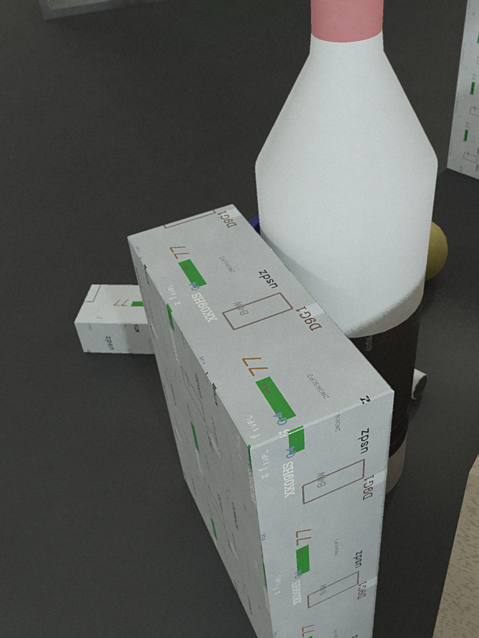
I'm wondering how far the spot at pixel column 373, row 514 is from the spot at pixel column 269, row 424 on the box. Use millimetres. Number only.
89

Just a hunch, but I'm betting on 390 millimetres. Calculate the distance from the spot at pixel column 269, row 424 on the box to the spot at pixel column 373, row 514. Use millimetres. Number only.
89

